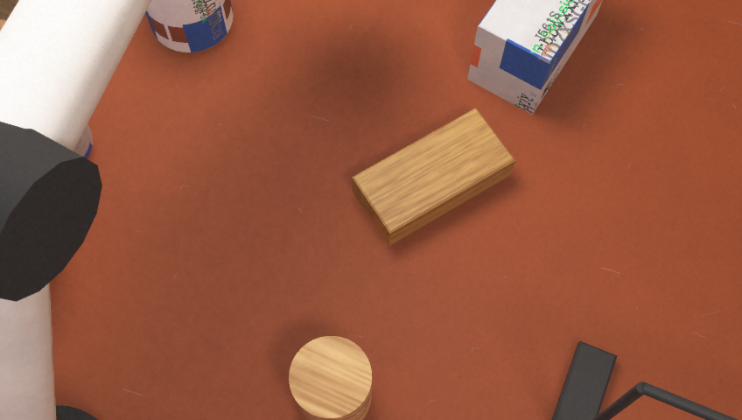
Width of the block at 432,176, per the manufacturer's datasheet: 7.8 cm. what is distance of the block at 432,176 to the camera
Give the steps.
True size = 7.8 cm (from the question)
Endpoints: (414, 142), (452, 208)
Size in pixels = sqrt((452 - 414)^2 + (208 - 142)^2) = 76 px
Focal length: about 920 px
Depth = focal length * true size / size in pixels = 920 * 7.8 / 76 = 94.4 cm
